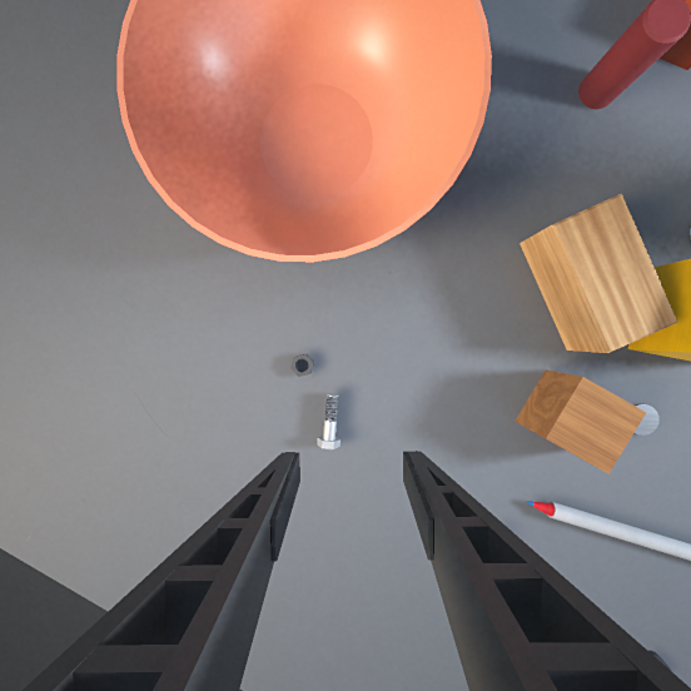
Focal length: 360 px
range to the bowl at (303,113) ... 22 cm
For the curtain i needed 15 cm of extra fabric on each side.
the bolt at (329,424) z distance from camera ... 21.9 cm
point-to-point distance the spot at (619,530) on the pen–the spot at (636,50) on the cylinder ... 26.1 cm
